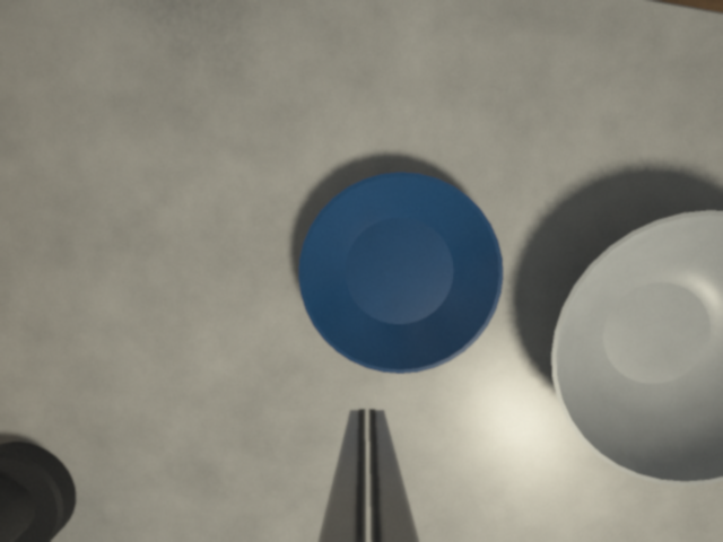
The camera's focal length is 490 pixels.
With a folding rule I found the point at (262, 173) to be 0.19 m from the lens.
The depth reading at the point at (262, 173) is 0.19 m.
